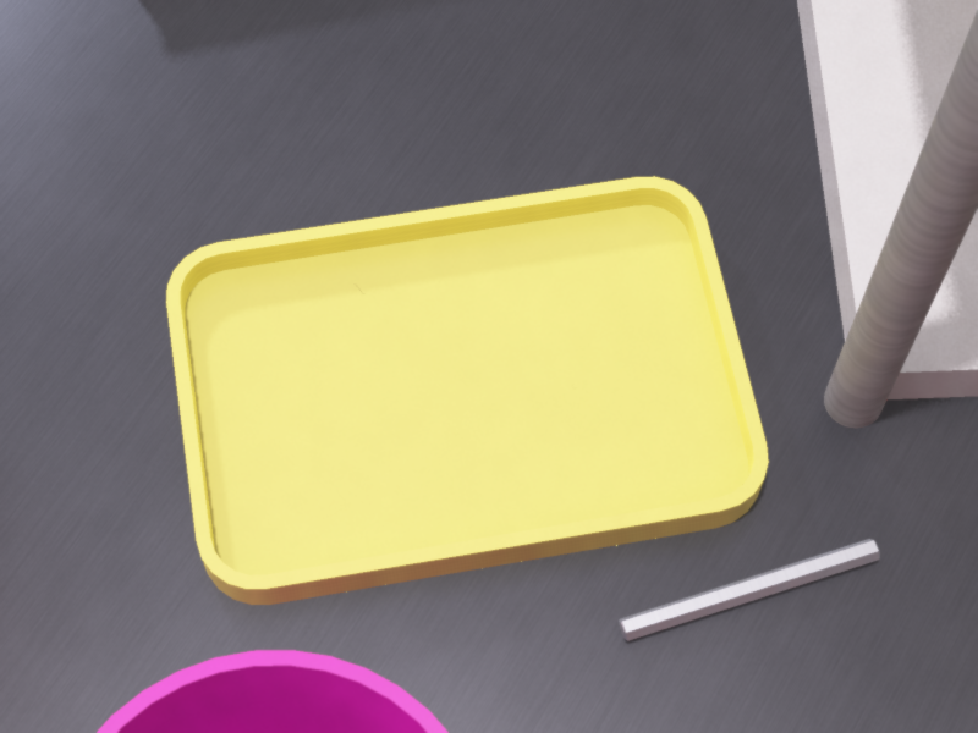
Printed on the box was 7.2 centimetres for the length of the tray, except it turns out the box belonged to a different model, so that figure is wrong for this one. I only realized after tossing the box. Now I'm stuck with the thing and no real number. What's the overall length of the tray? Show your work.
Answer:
Distance ~ 46.8 cm
Edge pixels: (183, 433), (739, 341)
Size in pixels = sqrt((739 - 183)**2 + (433 - 341)**2) = 564 px
Focal length ~ 1910 px
True size = distance * size in pixels / focal length = 46.8 * 564 / 1910 = 13.8 cm
